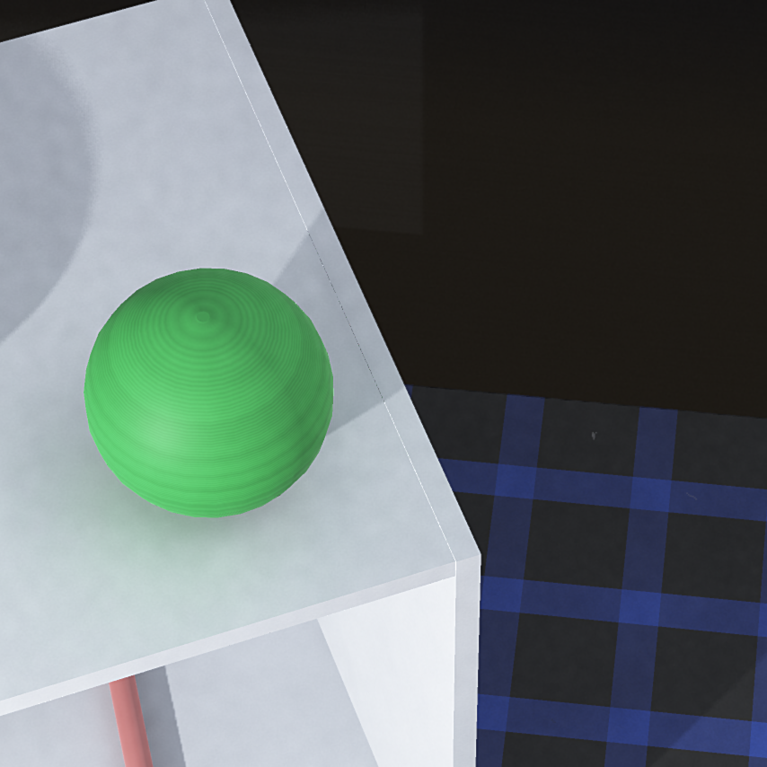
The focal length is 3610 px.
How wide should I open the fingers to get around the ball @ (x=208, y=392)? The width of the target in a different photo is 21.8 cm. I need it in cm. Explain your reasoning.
Depth ~ 95.2 cm
Opposite edges: (120, 304), (296, 480)
Size in pixels = sqrt((296 - 120)**2 + (480 - 304)**2) = 249 px
Actual size = depth * size in pixels / focal length = 95.2 * 249 / 3610 = 6.6 cm
